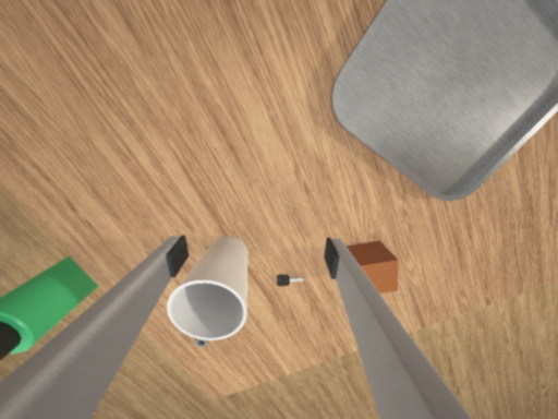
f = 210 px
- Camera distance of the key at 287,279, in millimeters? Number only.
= 317
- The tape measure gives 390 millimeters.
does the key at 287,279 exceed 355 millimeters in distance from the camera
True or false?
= true
